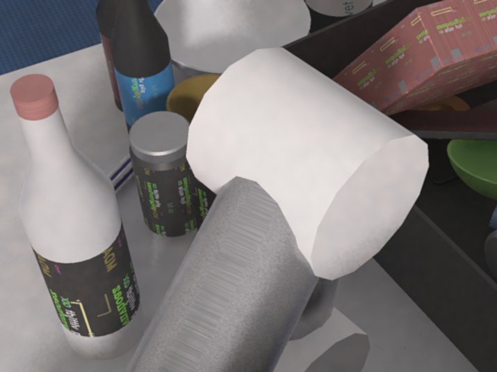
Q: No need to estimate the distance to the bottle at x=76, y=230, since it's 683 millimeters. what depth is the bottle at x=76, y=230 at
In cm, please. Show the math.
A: Distance = 68.3 cm (your figure)
No estimate is needed, so the answer is 68.3 cm.
